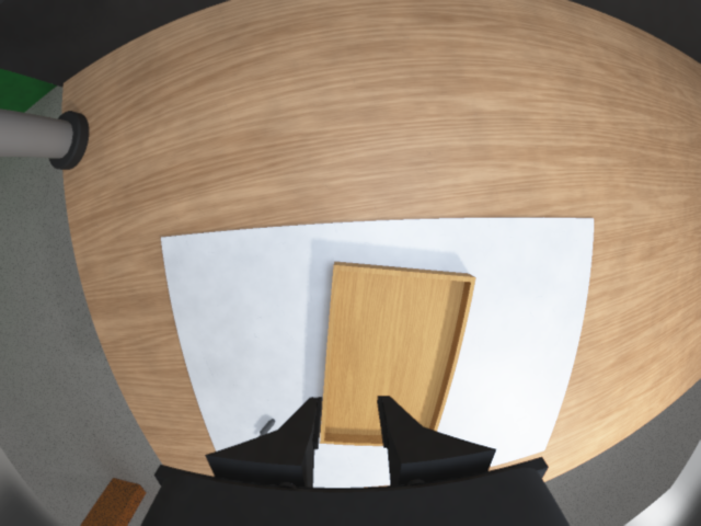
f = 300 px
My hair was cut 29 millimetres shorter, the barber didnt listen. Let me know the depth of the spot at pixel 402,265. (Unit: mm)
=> 348 millimetres
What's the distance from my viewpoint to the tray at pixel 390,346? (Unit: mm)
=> 365 millimetres
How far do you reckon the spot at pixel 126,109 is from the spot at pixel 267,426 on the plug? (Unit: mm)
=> 487 millimetres
